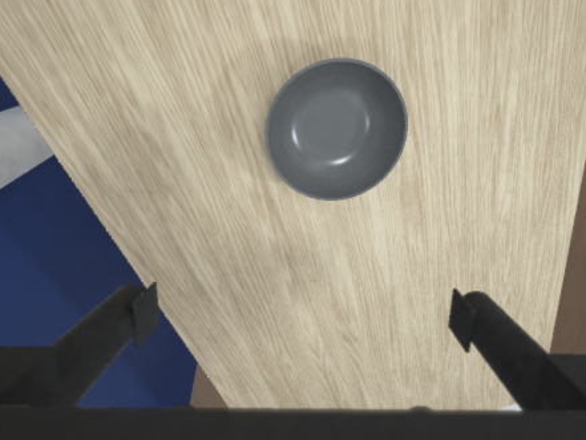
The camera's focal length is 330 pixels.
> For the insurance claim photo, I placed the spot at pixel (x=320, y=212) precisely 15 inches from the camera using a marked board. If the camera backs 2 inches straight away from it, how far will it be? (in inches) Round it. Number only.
17
